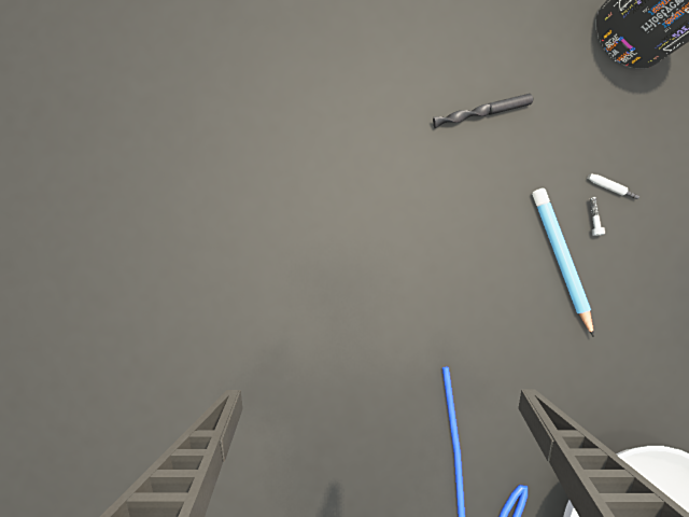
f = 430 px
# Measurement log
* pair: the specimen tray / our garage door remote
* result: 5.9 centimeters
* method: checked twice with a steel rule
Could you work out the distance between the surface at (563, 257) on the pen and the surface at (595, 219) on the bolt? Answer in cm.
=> approximately 4.8 cm
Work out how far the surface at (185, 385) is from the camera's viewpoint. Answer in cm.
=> approximately 29.5 cm
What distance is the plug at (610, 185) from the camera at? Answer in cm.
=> approximately 36.2 cm
